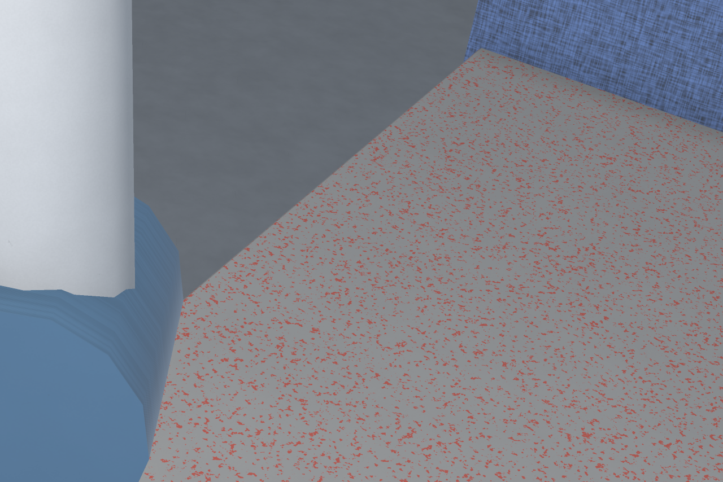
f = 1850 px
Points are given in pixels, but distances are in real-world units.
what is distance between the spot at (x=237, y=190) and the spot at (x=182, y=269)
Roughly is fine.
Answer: approx. 25 centimeters
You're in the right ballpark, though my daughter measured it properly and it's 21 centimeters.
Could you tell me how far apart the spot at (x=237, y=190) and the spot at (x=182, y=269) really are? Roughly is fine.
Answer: 21 centimeters
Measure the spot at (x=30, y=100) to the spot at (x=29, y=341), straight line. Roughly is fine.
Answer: approx. 7 centimeters
